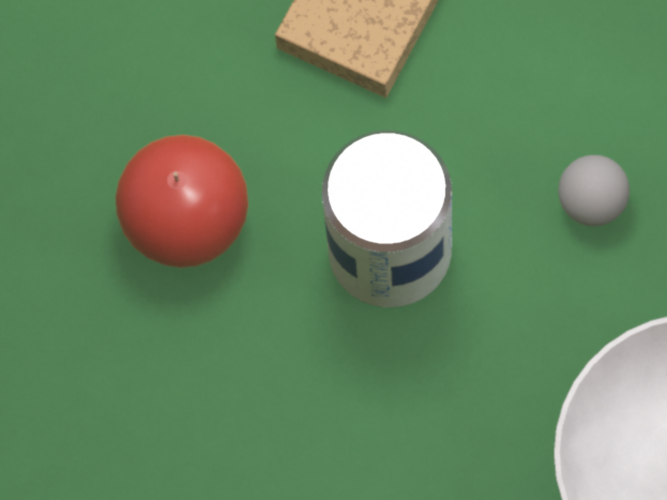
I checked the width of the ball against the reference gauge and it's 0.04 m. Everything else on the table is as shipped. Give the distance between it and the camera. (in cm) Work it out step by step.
Real size = 4.0 cm (given)
Edges: (569, 215), (618, 166)
Apparent size = sqrt((618 - 569)**2 + (215 - 166)**2) = 69 px
Focal length ~ 3090 px
Distance from the camera = focal length * real size / apparent size = 3090 * 4.0 / 69 = 179.1 cm
